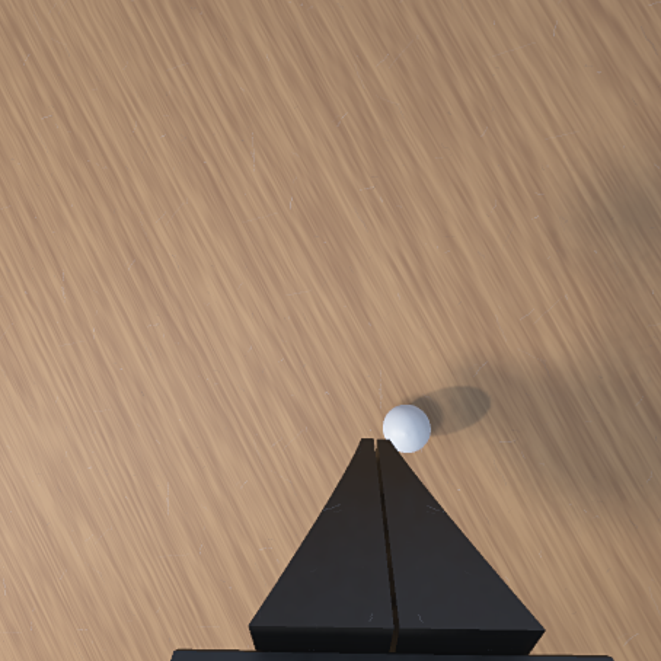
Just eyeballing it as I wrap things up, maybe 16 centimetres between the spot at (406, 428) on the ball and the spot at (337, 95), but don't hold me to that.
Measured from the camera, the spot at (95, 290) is 25.3 centimetres away.
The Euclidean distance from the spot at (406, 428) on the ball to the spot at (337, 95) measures 19.8 centimetres.
